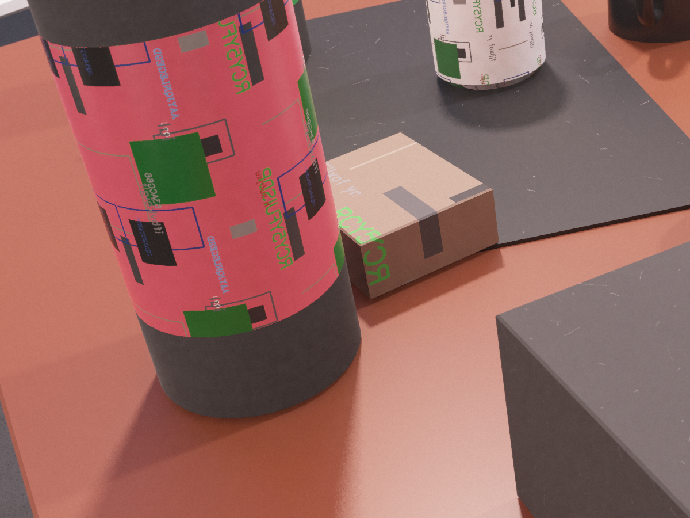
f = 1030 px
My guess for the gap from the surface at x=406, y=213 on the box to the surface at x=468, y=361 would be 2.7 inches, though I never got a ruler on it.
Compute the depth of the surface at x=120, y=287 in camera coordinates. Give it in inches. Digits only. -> 20
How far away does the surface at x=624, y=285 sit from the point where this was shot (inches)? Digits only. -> 12.1
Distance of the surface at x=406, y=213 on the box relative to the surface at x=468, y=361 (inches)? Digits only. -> 3.1
